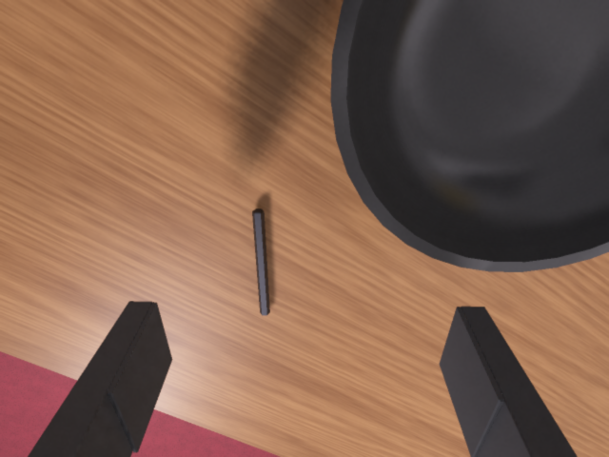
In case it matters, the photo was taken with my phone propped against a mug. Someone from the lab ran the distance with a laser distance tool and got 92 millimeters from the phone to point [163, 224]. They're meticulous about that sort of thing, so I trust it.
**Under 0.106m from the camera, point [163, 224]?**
yes

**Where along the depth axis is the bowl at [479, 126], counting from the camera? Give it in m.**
0.076m

